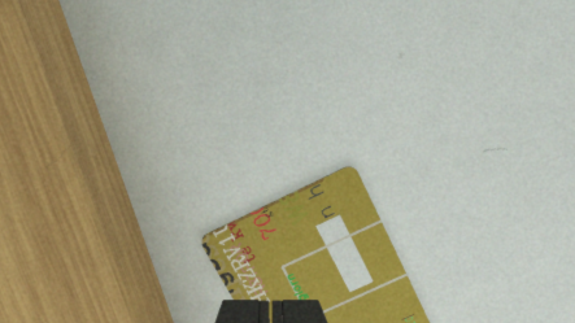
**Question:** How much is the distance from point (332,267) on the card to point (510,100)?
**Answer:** 7.4 centimetres

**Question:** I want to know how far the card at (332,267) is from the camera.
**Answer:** 17.8 centimetres

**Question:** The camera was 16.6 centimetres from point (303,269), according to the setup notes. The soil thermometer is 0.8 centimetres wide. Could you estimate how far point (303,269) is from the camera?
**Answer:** 16.6 centimetres

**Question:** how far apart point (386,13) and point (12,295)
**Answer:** 11.9 centimetres

